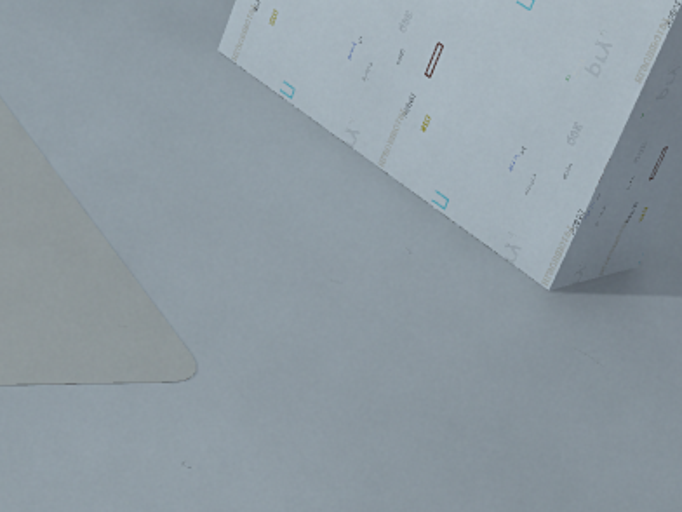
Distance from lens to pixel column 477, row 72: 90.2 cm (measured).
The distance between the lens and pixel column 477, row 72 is 90.2 cm.
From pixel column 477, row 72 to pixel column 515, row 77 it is 2.1 cm.
